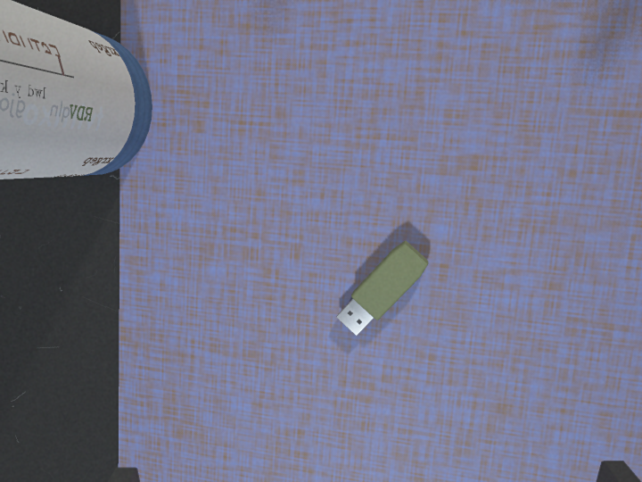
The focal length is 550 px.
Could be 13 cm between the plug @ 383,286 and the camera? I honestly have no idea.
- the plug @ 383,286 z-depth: 23 cm
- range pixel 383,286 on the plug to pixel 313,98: 8 cm
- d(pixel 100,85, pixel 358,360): 16 cm
